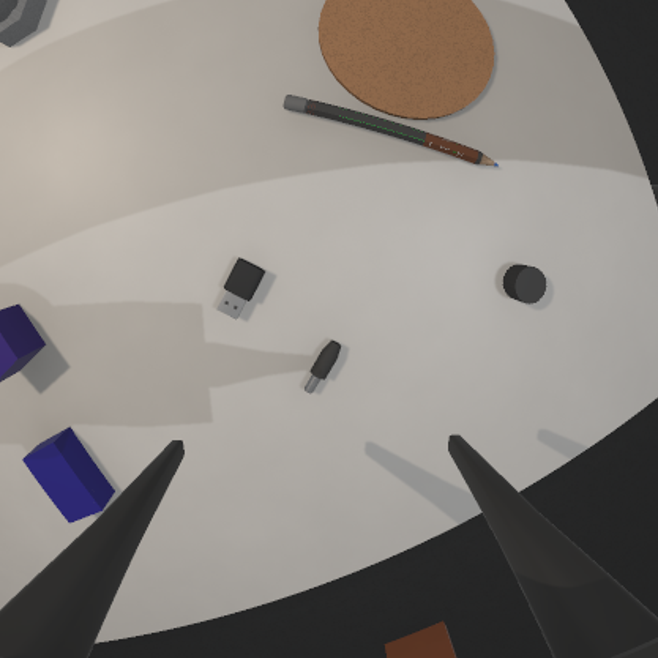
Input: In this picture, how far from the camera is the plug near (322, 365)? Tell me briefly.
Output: That's 22.8 cm.
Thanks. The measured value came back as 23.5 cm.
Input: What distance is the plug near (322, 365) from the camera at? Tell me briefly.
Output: That's given as 23.5 cm.
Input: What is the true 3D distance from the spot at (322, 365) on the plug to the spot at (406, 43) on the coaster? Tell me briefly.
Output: Straight line: 19 cm.
